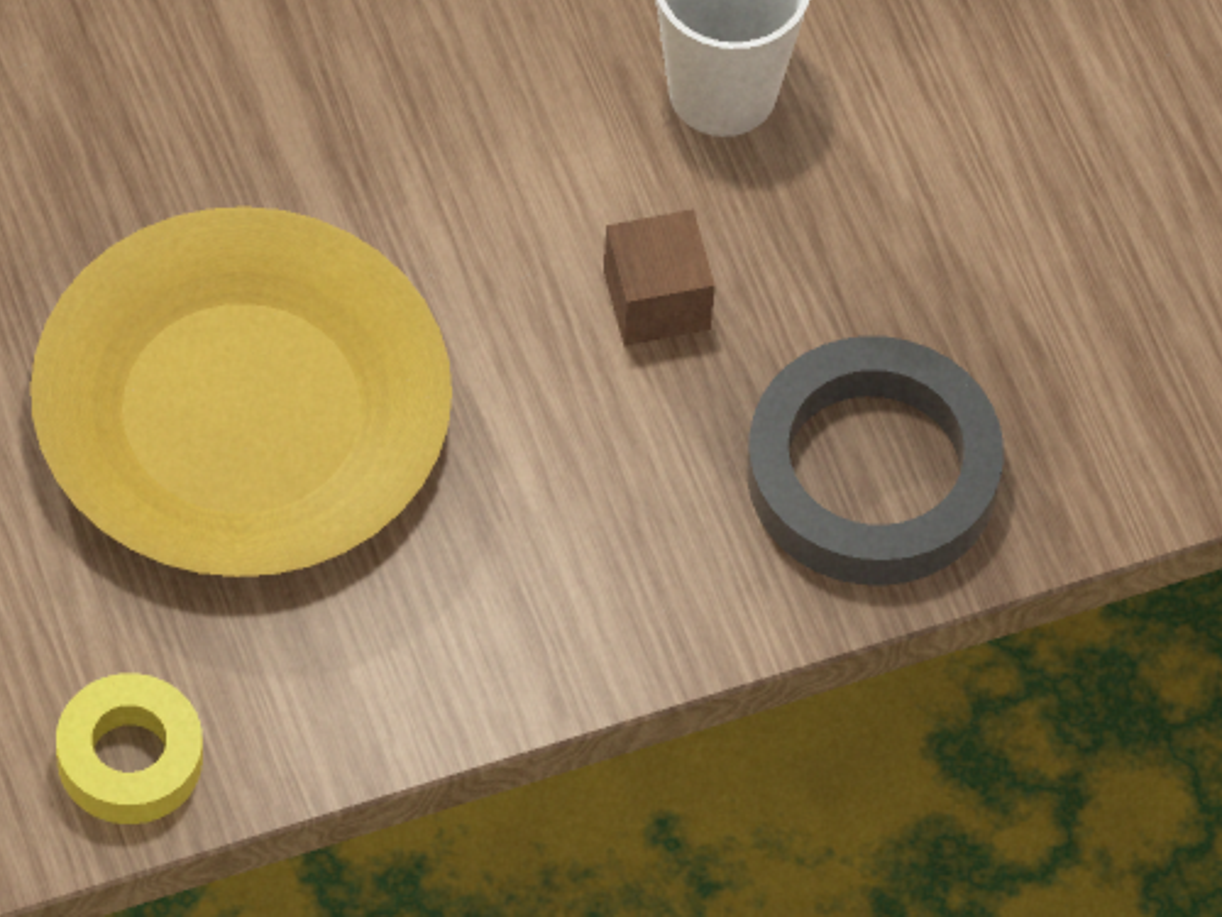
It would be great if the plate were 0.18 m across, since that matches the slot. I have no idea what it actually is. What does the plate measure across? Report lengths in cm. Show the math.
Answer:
Depth: about 352.3 cm
Opposite edges: (32, 392), (450, 392)
Span in the image = 450 - 32 = 418 px
Focal length: about 8100 px
Real span = depth * span in the image / focal length = 352.3 * 418 / 8100 = 18.2 cm
